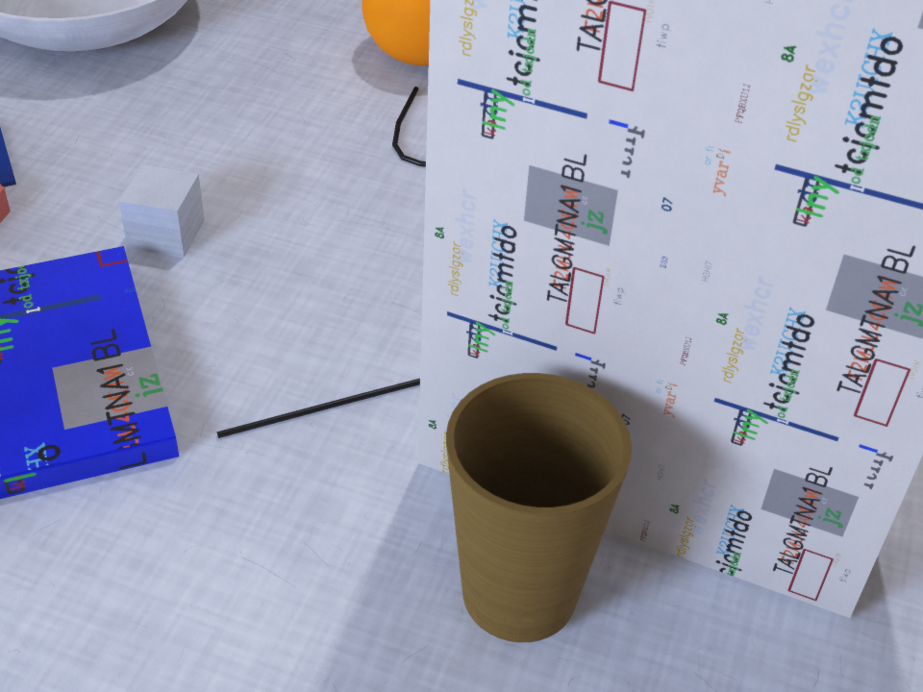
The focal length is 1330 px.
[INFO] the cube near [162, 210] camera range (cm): 70.1
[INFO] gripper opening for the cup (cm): 6.4
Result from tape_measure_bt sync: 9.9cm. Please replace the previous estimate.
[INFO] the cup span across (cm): 9.9
